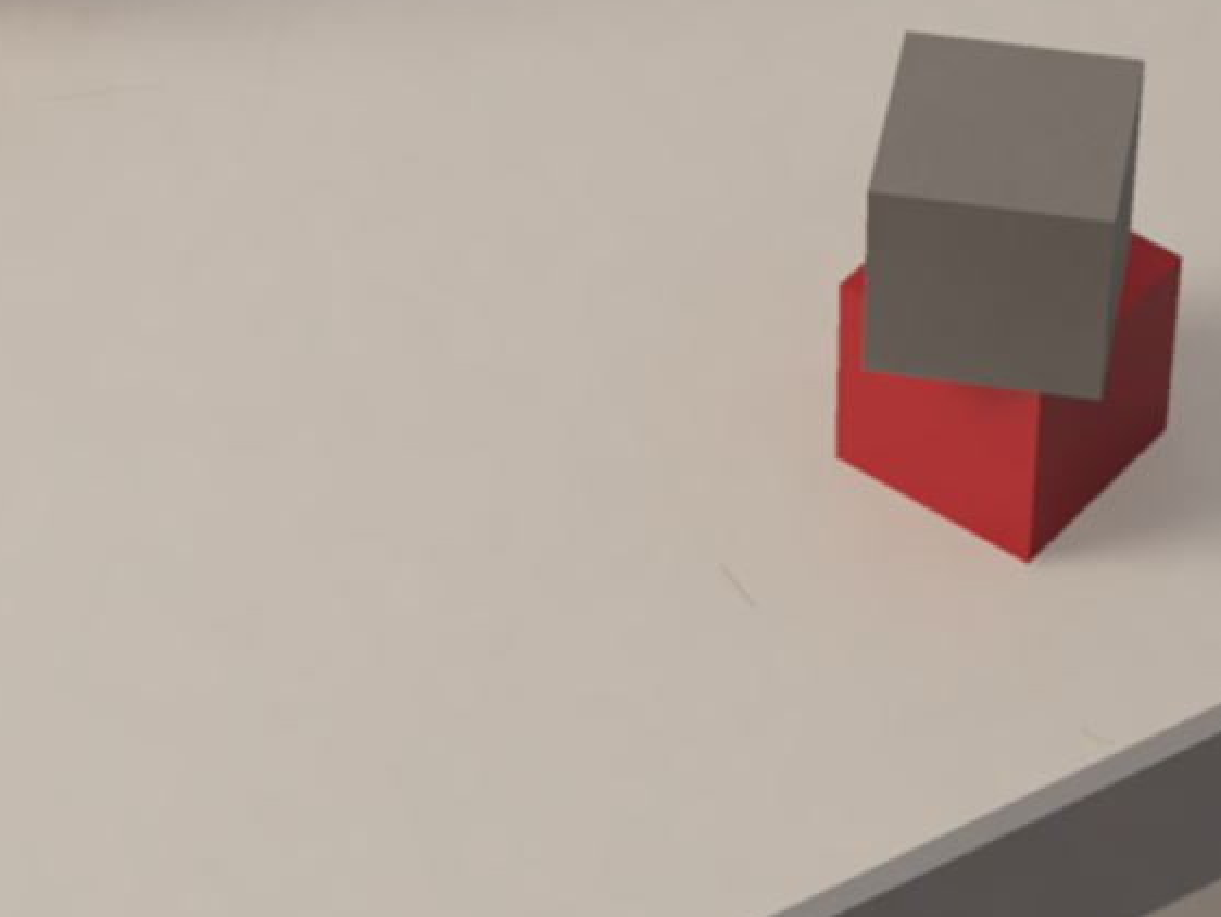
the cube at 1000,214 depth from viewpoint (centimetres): 51.2
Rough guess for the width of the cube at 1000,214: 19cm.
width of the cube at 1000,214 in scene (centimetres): 2.7
